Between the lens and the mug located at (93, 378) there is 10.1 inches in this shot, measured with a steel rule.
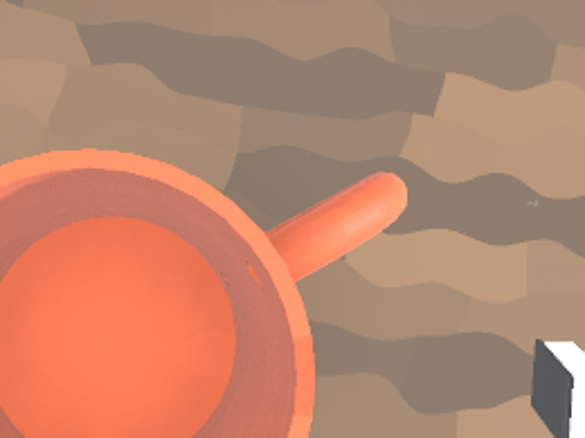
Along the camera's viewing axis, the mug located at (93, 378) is 10.1 inches out.
